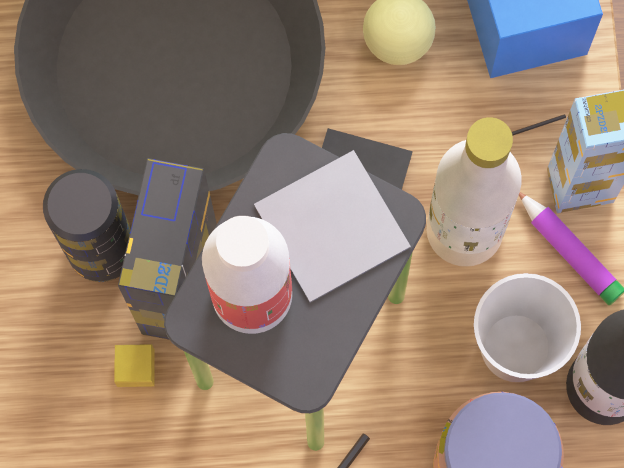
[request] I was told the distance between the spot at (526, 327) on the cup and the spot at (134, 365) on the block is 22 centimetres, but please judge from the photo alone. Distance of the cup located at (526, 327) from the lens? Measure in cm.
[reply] 141.1 cm
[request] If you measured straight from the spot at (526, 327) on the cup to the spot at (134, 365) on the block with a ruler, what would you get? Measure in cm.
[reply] 29.9 cm
